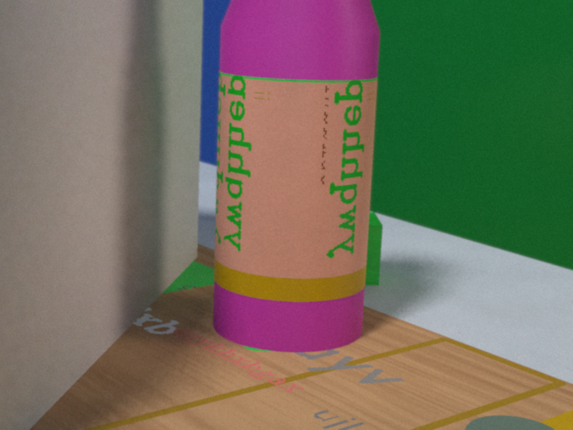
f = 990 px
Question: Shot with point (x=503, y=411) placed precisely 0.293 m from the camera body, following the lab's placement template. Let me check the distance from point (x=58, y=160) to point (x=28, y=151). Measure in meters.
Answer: 0.021 m.

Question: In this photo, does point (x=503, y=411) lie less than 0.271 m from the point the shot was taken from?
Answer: No.

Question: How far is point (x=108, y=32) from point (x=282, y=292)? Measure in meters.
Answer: 0.101 m.

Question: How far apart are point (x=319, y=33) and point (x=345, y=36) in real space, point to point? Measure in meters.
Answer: 0.009 m.

